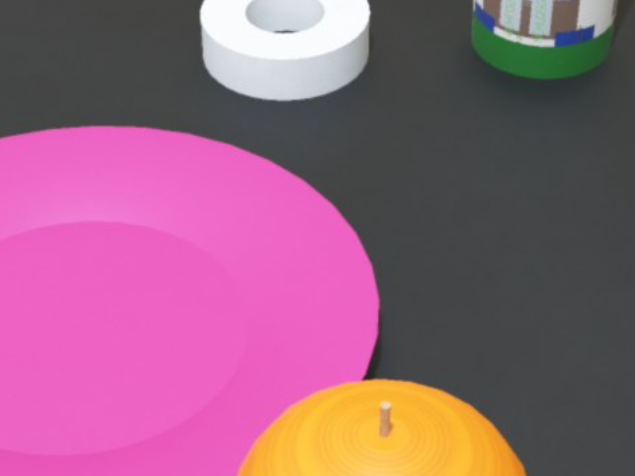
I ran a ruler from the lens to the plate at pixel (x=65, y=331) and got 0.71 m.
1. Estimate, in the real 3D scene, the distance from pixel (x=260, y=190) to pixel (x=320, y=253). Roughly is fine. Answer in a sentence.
The segment joining pixel (x=260, y=190) and pixel (x=320, y=253) has a length of 0.05 m.
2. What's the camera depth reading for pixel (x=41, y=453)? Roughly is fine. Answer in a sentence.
The camera is separated from pixel (x=41, y=453) by 0.65 m.
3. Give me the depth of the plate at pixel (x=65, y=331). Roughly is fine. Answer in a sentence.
The camera is separated from the plate at pixel (x=65, y=331) by 0.71 m.
